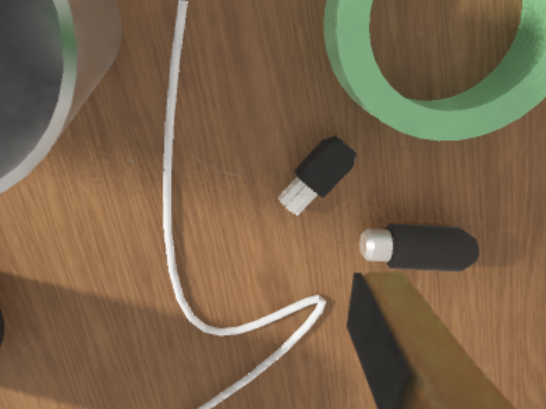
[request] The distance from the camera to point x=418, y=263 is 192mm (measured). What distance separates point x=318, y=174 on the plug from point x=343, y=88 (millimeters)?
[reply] 34mm
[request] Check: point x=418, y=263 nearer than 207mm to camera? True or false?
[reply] true
